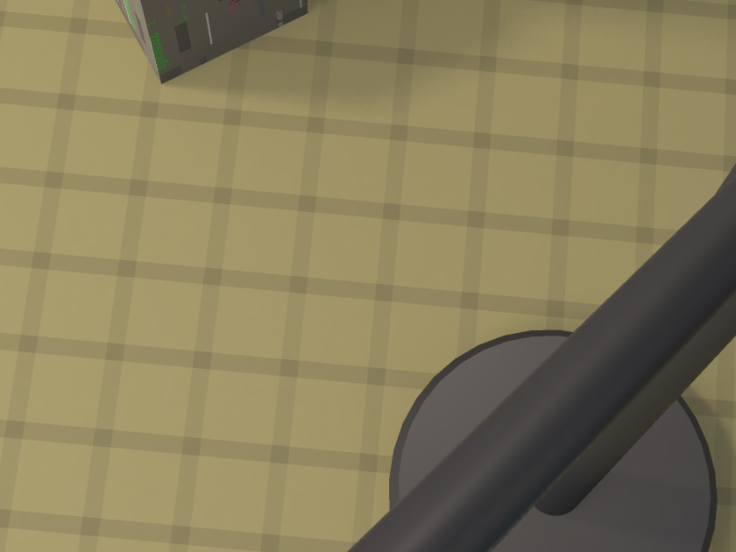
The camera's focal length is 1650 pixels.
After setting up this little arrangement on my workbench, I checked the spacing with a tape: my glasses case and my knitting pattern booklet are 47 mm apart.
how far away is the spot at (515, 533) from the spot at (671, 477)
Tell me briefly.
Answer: The Euclidean distance from the spot at (671, 477) to the spot at (515, 533) measures 57 mm.
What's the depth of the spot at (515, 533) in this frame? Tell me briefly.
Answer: The spot at (515, 533) has a depth from the camera of 556 mm.
